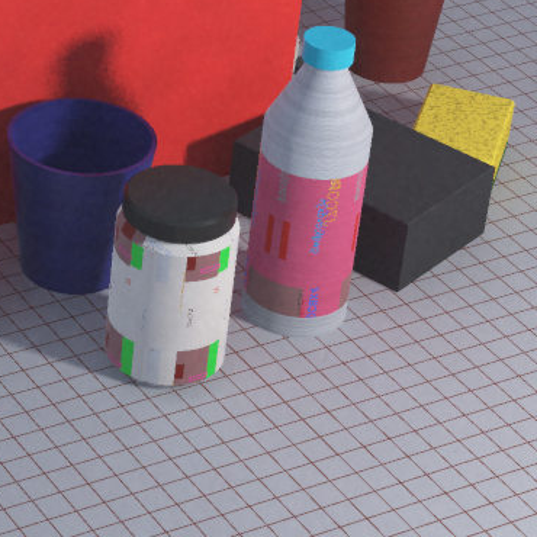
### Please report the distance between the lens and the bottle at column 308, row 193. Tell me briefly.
The z-distance from the camera to the bottle at column 308, row 193 is 5.1 ft.

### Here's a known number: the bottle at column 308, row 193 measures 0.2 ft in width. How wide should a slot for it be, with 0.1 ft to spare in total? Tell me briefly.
That comes to 0.3 ft.

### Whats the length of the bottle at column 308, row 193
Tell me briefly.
The longest visible dimension of the bottle at column 308, row 193 is 0.6 ft.

